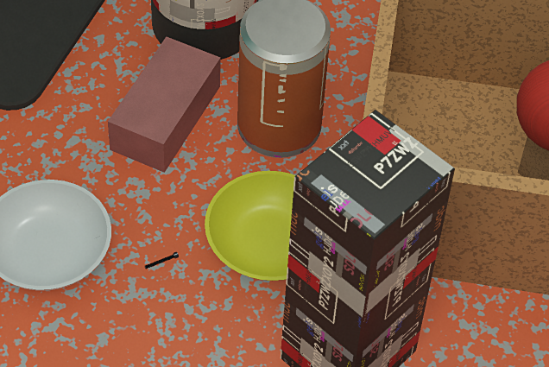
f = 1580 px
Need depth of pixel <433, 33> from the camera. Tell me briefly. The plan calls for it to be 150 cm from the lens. About 123.6 cm from the camera.
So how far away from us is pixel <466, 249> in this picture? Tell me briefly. Depth: 113.6 cm.
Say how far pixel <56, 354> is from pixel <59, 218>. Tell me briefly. Roughly 11.4 cm in a straight line.
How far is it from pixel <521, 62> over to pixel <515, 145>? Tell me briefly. Roughly 6.6 cm.
